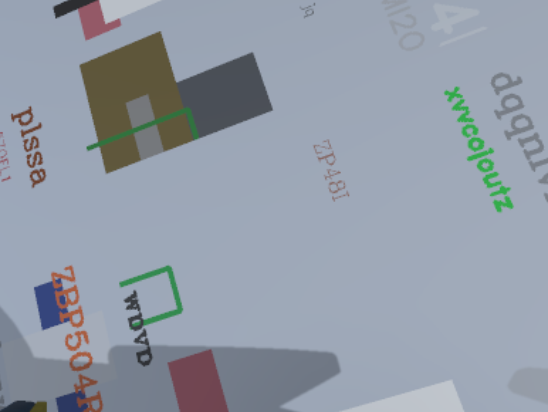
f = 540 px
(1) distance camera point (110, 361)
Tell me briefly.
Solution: 17.5 centimeters or so.
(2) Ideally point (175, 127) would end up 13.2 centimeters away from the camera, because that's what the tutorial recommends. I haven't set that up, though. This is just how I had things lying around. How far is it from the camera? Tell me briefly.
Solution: 18.5 centimeters from the camera.
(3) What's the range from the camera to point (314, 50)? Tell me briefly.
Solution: Approximately 18.1 centimeters.
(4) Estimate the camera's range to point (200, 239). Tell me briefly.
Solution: 17.7 centimeters, roughly.
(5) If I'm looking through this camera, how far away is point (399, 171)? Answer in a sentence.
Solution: I'd say 17 centimeters.
